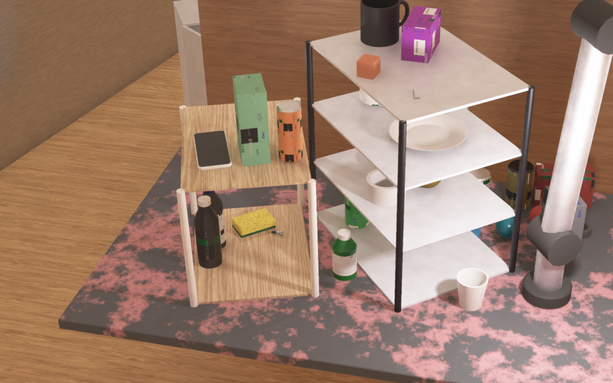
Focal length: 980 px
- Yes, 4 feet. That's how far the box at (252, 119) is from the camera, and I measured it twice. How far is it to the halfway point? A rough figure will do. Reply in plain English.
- It works out to 2 feet.
